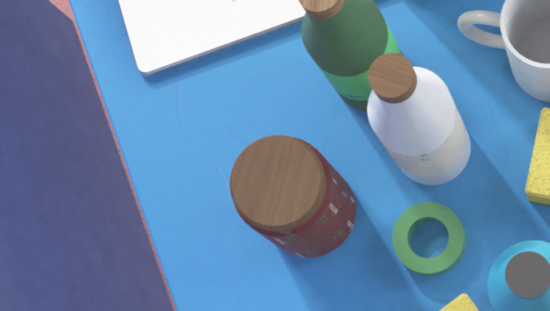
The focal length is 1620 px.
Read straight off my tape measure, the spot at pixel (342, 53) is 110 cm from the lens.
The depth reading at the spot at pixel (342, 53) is 110 cm.
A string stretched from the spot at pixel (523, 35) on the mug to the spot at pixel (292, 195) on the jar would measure 24.2 cm.
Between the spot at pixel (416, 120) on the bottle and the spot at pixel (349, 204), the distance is 14.6 cm.
